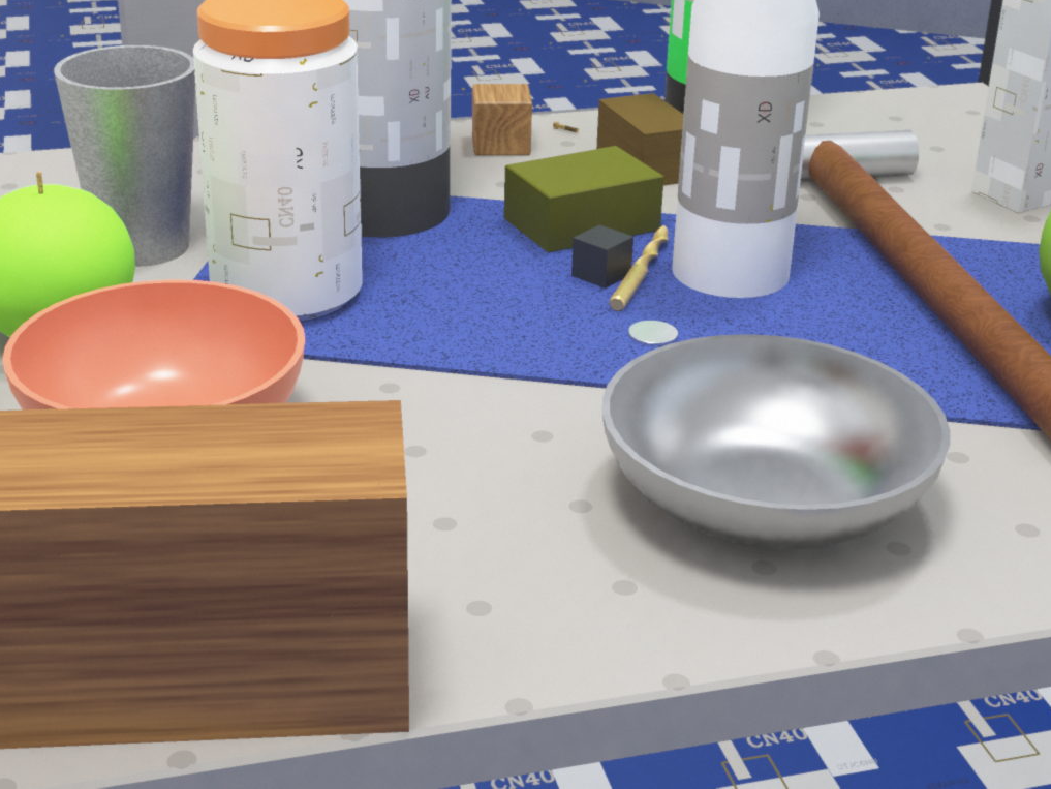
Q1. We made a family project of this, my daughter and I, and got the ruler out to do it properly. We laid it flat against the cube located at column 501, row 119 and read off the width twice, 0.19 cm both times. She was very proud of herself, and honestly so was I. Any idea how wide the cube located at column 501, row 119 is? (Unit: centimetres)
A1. Roughly 3.5 cm. The 0.19 cm figure must have the wrong number or unit.

